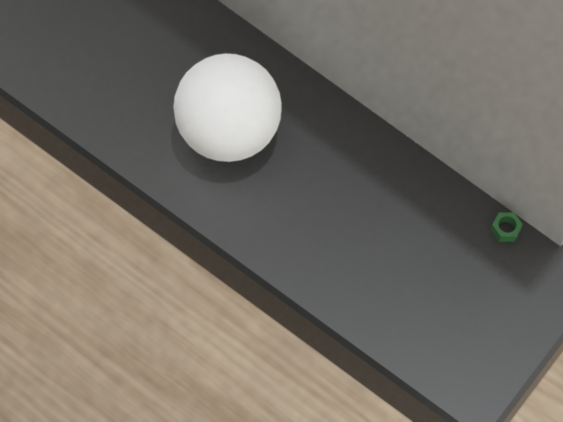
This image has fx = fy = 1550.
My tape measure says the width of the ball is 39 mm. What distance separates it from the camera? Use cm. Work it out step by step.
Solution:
Real size = 3.9 cm (from the question)
Edge pixels: (173, 107), (281, 107)
Size in the image = 281 − 173 = 108 px
Depth = focal length × real size ÷ size in the image = 1550 × 3.9 ÷ 108 = 56.0 cm
